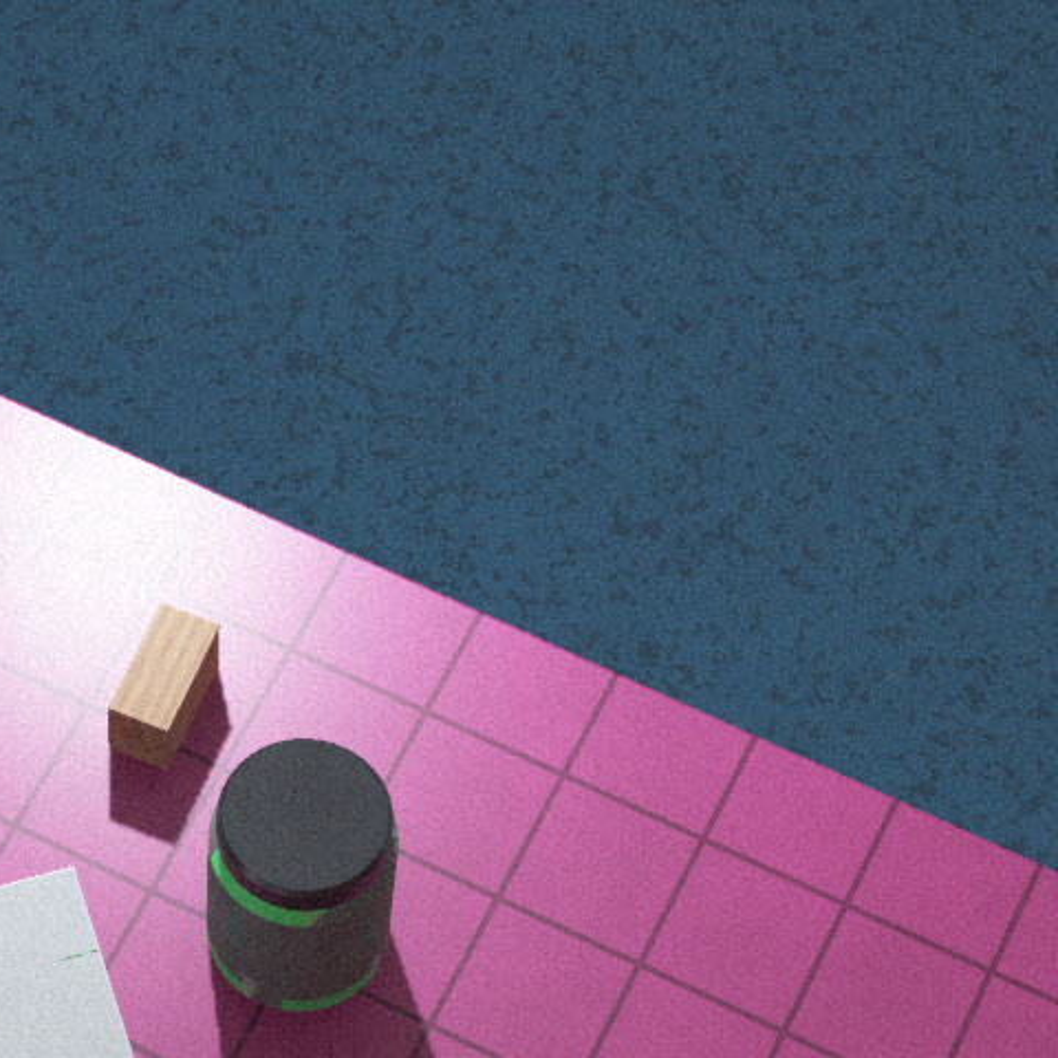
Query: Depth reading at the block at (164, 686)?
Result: 1.54 metres.
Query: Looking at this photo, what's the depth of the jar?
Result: 1.43 metres.
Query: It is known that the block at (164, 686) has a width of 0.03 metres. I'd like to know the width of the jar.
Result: 0.07 metres.
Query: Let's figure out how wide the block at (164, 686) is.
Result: 0.03 metres.
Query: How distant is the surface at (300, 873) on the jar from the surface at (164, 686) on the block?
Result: 0.14 metres.
